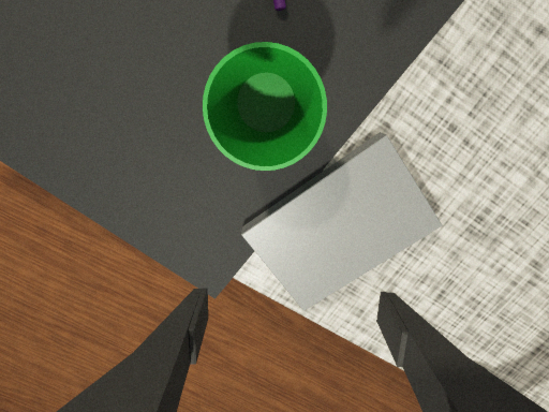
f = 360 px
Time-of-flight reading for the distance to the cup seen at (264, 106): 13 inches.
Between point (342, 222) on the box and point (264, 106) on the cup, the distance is 5 inches.
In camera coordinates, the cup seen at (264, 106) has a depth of 13 inches.
